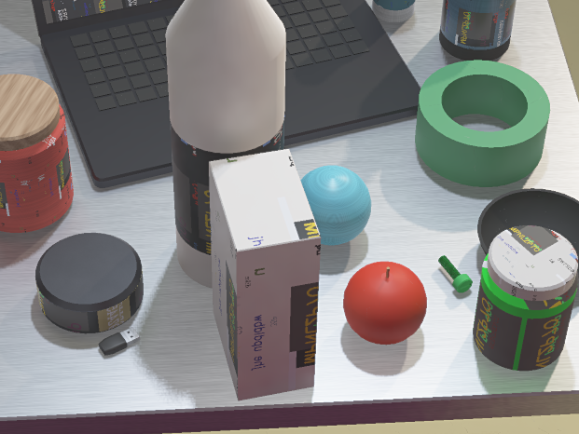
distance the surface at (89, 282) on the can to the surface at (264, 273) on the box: 19.4 centimeters.
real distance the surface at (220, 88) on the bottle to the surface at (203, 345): 22.7 centimeters.
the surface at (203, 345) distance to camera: 122.1 centimeters.
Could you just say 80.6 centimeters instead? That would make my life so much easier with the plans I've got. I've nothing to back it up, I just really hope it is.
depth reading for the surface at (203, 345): 122.1 centimeters.
